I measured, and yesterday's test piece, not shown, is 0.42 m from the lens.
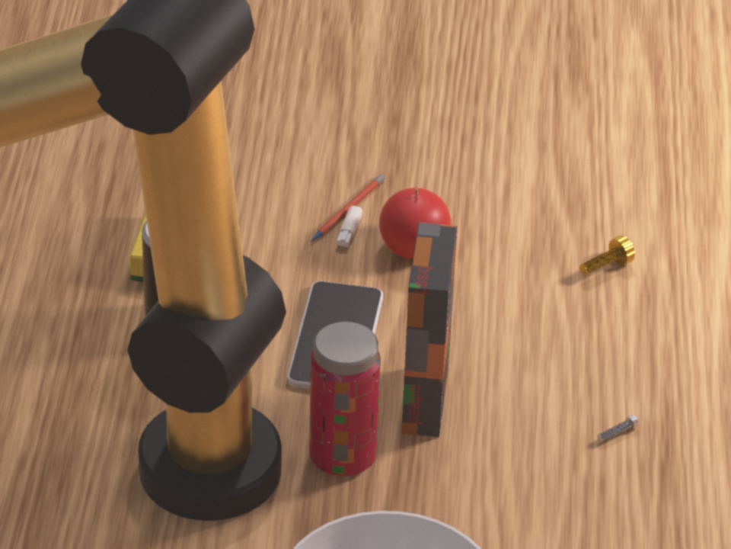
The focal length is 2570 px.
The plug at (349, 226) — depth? Roughly 2.59 m.
